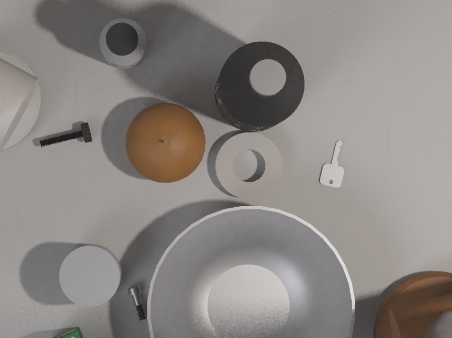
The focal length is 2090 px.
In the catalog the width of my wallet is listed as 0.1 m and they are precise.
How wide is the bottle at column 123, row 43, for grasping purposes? 0.04 m
